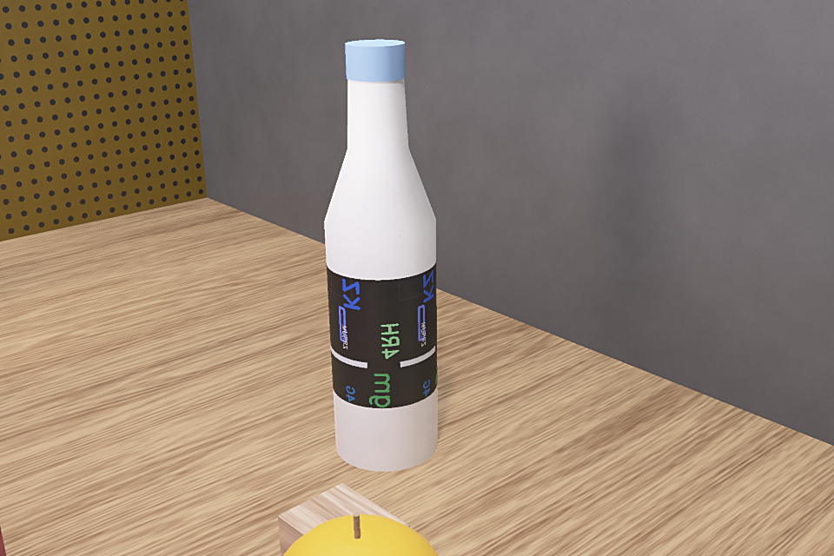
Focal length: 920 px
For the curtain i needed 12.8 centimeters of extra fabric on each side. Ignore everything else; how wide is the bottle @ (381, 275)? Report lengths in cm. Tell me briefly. 5.8 cm
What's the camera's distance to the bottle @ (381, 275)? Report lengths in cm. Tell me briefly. 47.5 cm from the camera.
